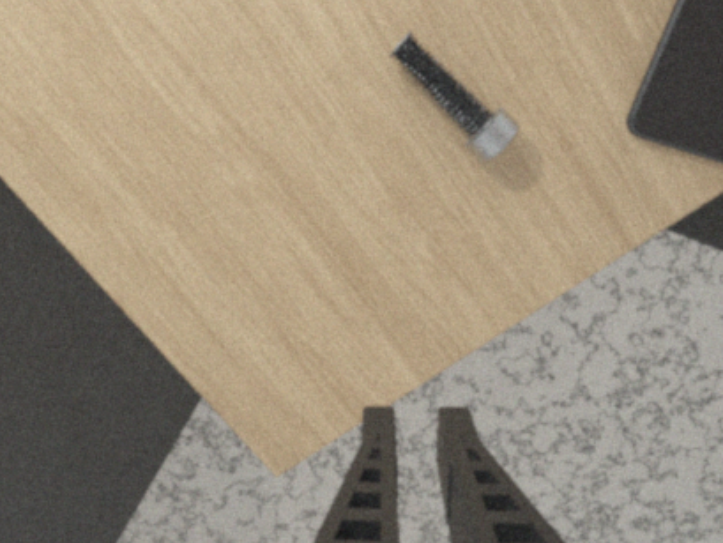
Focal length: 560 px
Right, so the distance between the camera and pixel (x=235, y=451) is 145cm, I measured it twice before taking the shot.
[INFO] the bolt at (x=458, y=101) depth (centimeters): 33
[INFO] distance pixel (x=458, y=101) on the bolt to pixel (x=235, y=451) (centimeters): 132
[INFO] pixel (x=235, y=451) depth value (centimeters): 145
